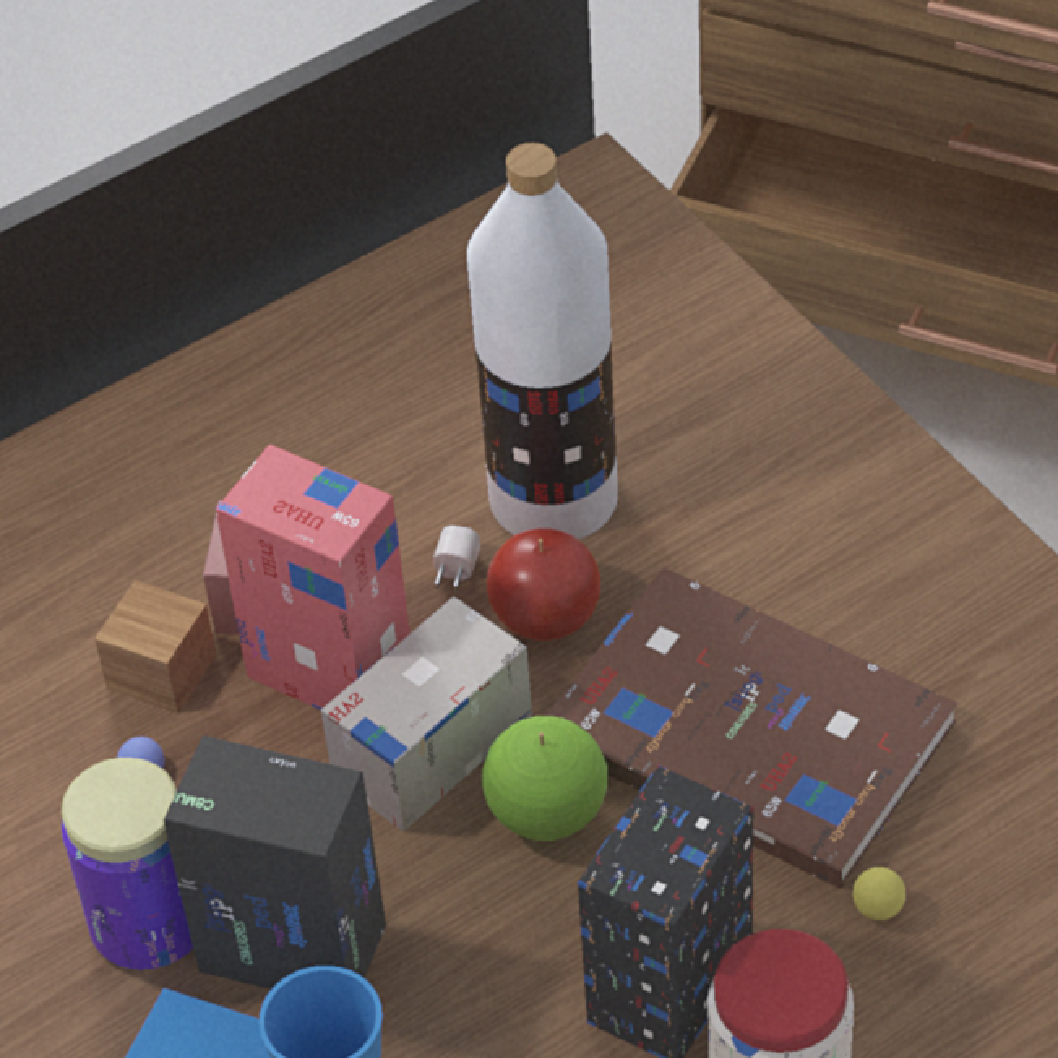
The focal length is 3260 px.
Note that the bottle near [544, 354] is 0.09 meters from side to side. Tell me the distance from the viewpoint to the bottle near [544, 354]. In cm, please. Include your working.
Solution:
Real span = 9.0 cm (as stated)
Endpoints: (476, 345), (611, 338)
Span in the image = √((611 - 476)² + (345 - 338)²) = 135 px
Distance from the camera = focal length · real span / span in the image = 3260 · 9.0 / 135 = 217.3 cm
